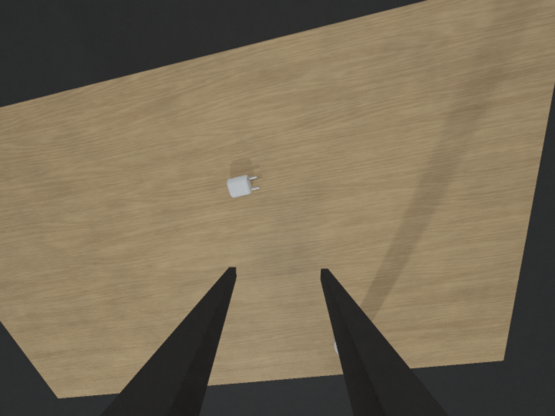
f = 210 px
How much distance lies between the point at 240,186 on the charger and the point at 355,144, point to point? Measured in 3D, the distance from the point at 240,186 on the charger to the point at 355,144 is 20.8cm.
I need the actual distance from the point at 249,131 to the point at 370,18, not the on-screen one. The segment joining the point at 249,131 and the point at 370,18 has a length of 23.7cm.
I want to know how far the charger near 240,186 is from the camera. Along the camera's viewing axis, the charger near 240,186 is 35.3cm out.
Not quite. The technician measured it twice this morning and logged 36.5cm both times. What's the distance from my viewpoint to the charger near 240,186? The camera sees the charger near 240,186 at a depth of 36.5cm.
